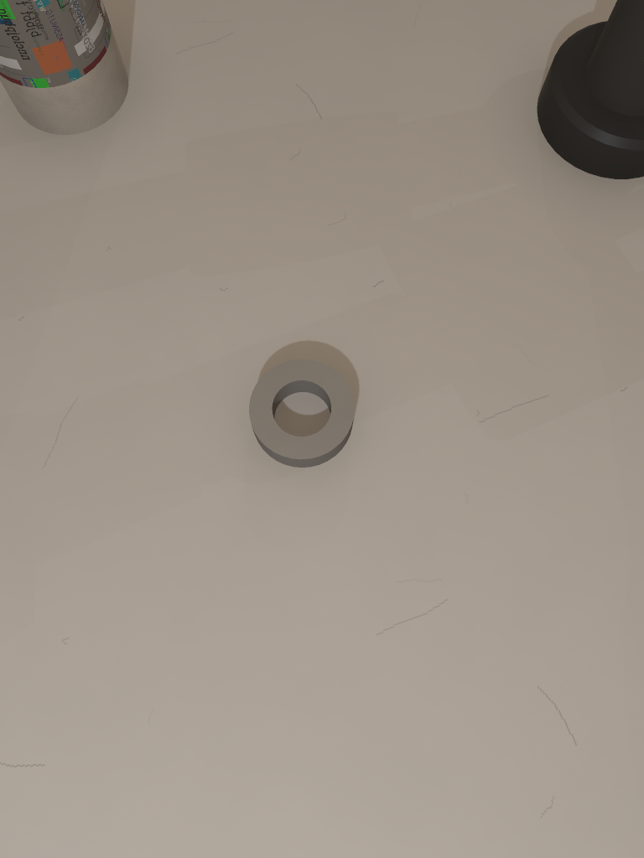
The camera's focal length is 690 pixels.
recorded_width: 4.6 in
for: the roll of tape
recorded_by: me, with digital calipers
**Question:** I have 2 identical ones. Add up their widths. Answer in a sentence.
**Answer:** That would be 9.2 in.

